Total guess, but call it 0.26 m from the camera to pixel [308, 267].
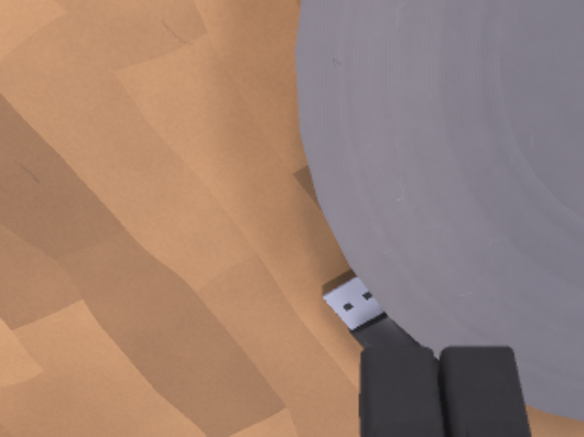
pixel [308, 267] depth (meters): 0.23
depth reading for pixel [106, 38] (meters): 0.2
